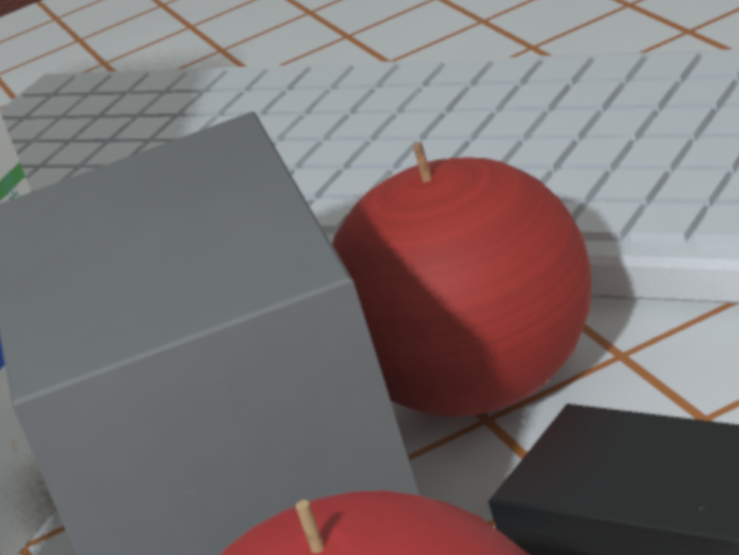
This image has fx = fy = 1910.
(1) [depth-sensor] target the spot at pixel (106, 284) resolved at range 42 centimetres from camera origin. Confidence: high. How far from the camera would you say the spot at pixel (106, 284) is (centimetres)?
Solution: 42 centimetres
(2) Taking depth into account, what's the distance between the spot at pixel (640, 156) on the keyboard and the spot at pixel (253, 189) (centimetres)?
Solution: 17.3 centimetres
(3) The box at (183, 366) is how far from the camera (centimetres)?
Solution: 39.1 centimetres
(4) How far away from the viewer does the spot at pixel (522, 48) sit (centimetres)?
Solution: 71.4 centimetres
